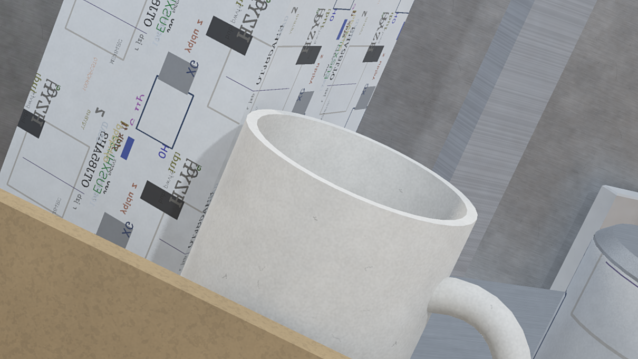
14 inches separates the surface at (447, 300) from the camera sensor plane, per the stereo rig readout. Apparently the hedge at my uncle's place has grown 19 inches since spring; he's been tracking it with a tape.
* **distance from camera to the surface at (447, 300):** 14 inches.
